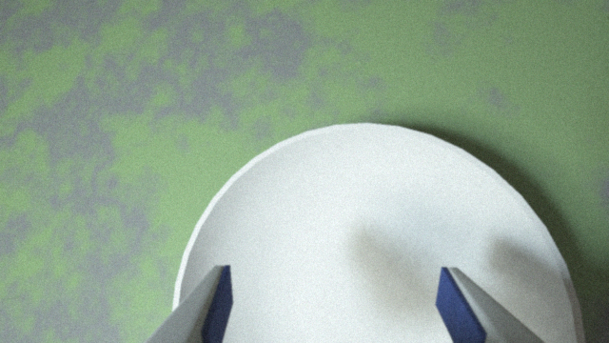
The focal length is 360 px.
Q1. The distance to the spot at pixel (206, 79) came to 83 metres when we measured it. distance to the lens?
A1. 83 metres can't be right. It looks like about 0.271 metres.

